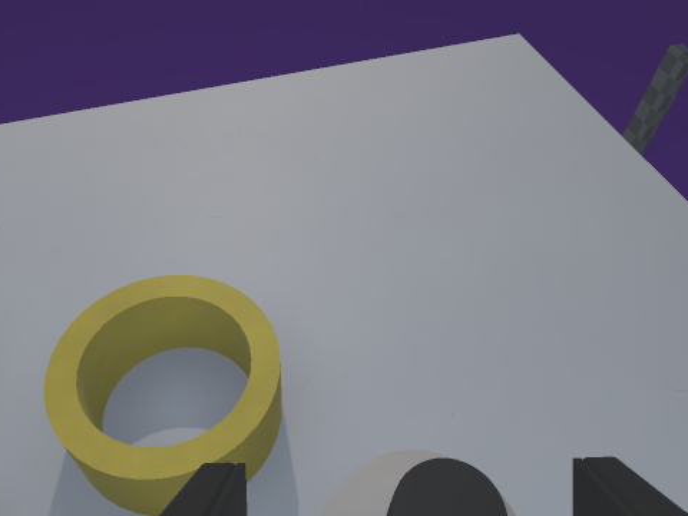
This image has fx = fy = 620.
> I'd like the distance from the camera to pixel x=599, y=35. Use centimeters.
About 214.1 centimeters
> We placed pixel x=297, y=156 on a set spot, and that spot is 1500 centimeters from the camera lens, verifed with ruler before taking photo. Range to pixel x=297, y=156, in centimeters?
I think there's been a mix-up: it looks like 44.2 centimeters, not 1500 centimeters.
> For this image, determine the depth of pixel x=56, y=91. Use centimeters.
About 175.4 centimeters
